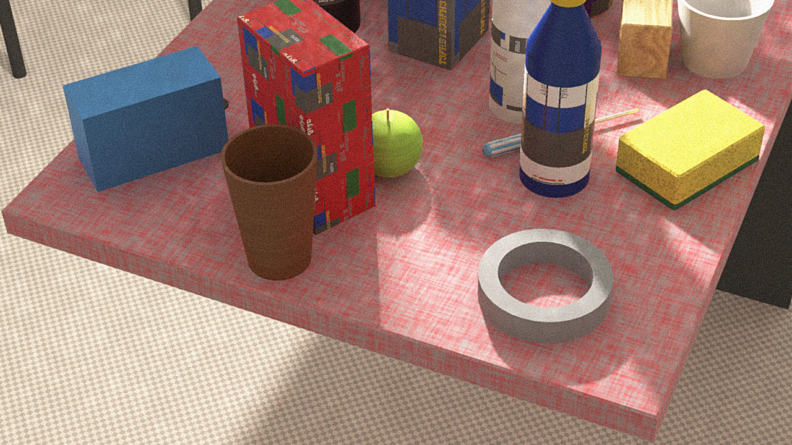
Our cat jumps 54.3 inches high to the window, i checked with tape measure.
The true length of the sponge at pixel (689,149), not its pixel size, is 4.7 inches.
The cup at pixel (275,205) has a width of 2.5 inches.
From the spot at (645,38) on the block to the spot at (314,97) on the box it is 15 inches.
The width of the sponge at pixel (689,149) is 3.2 inches.
